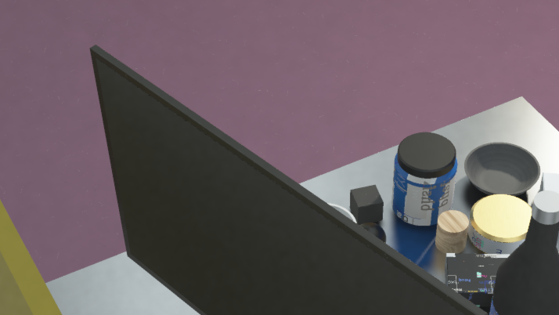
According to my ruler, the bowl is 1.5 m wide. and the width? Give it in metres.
Roughly 0.1 m. The 1.5 m figure must have the wrong number or unit.

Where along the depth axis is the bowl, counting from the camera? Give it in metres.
1.6 m

